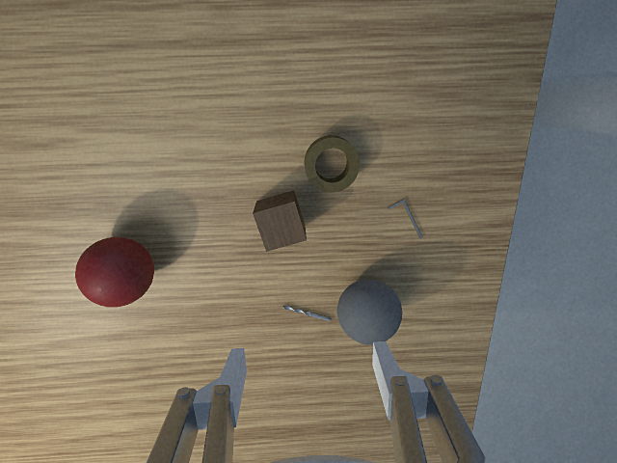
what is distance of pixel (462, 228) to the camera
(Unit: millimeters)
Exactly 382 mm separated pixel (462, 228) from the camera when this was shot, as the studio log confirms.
382 mm.

